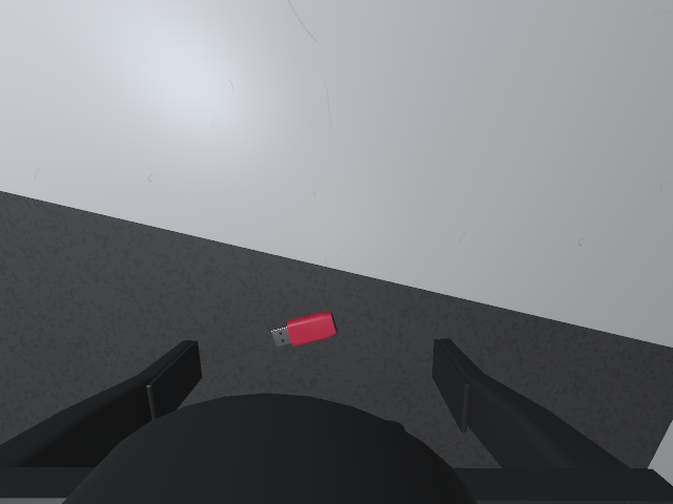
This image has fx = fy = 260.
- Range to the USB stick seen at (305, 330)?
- About 0.17 m.
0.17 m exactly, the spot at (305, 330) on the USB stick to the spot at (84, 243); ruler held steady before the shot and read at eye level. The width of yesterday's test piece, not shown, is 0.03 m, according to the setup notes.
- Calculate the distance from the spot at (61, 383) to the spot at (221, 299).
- Straight line: 0.15 m.
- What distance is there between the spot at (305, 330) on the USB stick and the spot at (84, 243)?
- 0.17 m
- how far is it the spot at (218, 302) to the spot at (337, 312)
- 0.09 m
